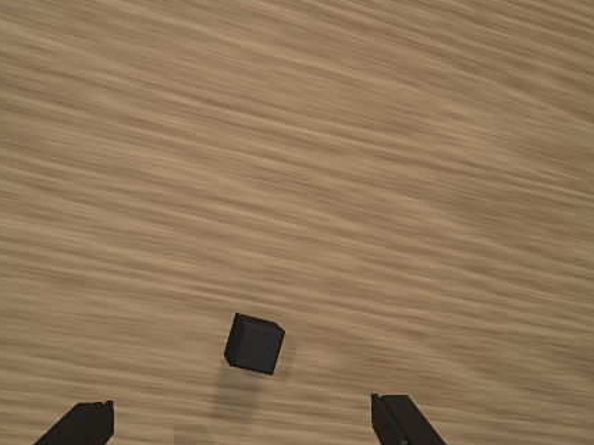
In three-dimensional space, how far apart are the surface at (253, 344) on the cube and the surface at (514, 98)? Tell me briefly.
Around 16.3 centimeters.
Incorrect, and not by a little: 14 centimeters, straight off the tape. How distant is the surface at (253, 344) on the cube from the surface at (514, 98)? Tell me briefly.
You said it's 14 centimeters.
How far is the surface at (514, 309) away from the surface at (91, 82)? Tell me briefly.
Straight line: 18.1 centimeters.
